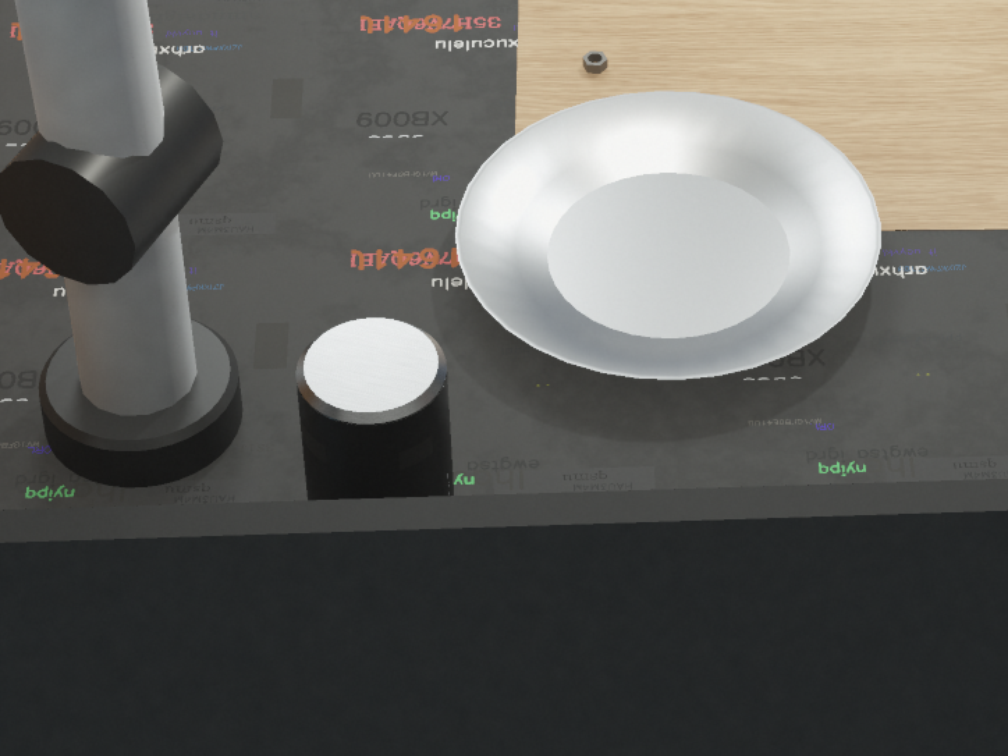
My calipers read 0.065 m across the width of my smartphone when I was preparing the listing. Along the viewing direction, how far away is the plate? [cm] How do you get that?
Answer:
Physical span ≈ 23.2 cm
Edge pixels: (457, 226), (879, 244)
Span in the image = √((879 − 457)² + (244 − 226)²) = 422 px
Focal length ≈ 3580 px
Distance from the camera = focal length × physical span ÷ span in the image = 3580 × 23.2 ÷ 422 = 196.8 cm
